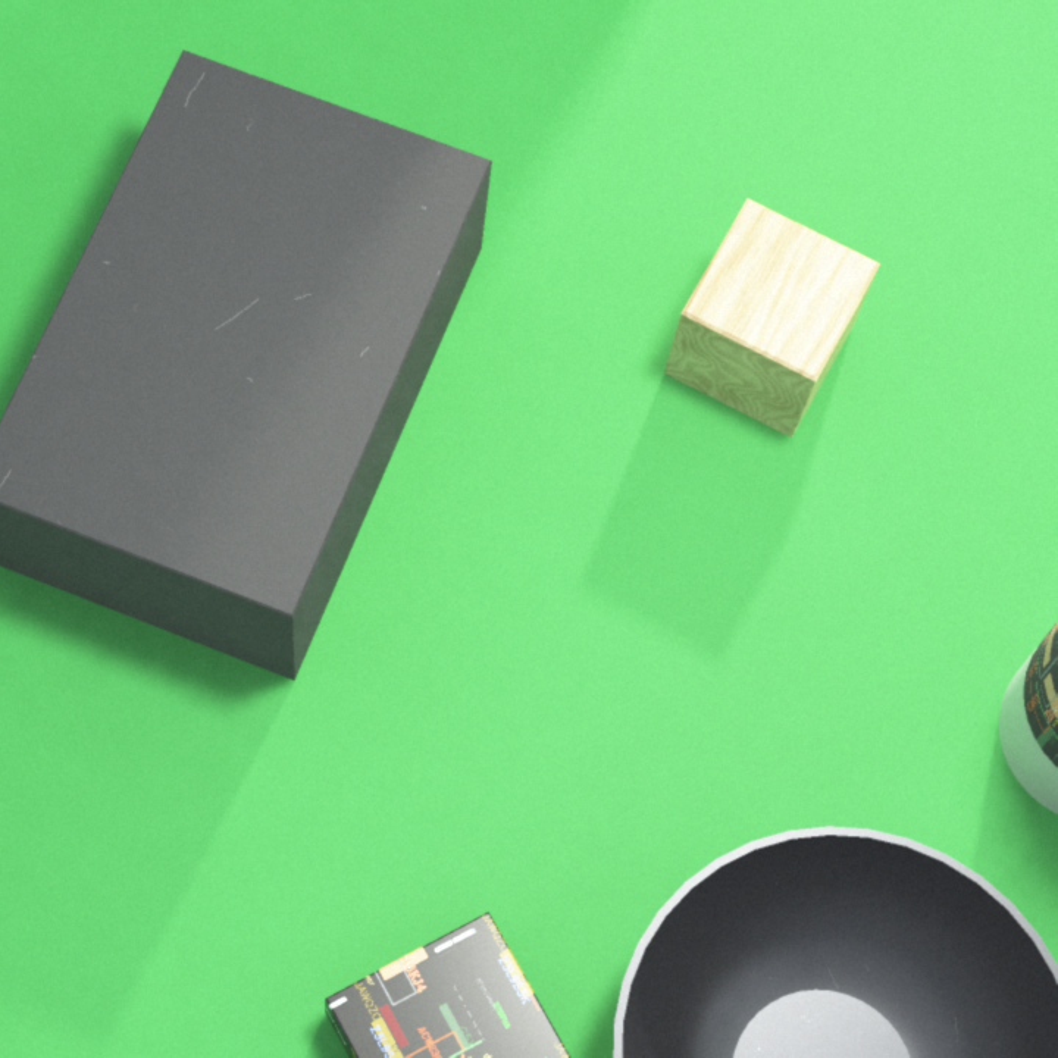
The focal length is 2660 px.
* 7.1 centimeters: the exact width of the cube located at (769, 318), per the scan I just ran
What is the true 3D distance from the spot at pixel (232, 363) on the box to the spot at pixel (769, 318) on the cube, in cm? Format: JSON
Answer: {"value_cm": 25}
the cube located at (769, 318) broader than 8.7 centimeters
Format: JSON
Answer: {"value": false}
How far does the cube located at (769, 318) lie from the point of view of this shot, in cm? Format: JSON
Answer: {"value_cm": 122.7}
